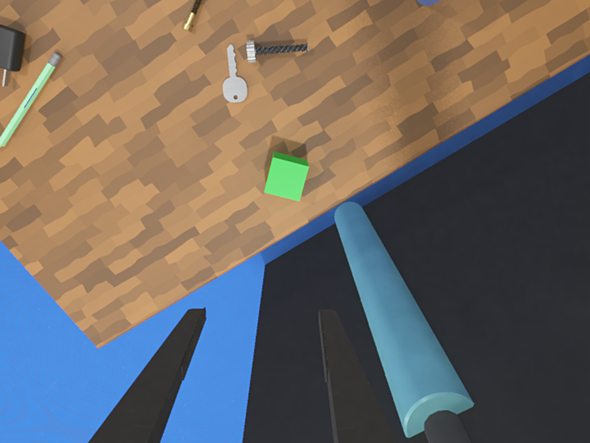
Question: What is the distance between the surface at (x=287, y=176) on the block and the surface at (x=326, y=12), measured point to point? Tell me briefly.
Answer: Close to 6 inches.

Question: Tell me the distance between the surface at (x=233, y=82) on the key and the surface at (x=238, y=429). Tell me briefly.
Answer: About 56.2 inches.

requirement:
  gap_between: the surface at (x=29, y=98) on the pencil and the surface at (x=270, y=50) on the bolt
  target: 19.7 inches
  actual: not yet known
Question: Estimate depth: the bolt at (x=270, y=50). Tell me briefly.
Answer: 15.4 inches, roughly.

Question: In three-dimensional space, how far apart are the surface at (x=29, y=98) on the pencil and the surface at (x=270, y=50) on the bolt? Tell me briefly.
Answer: I get 9 inches.

